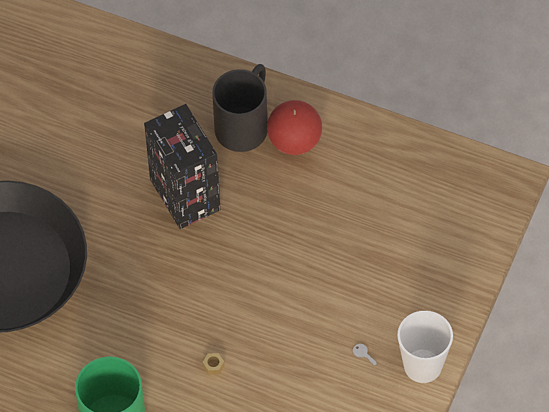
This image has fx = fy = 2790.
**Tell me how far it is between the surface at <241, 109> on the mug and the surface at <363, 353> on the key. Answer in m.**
Estimated: 0.43 m.

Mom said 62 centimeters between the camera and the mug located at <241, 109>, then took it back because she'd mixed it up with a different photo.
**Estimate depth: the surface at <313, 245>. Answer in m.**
Looks like 3.9 m.

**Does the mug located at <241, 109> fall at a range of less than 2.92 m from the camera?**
No.

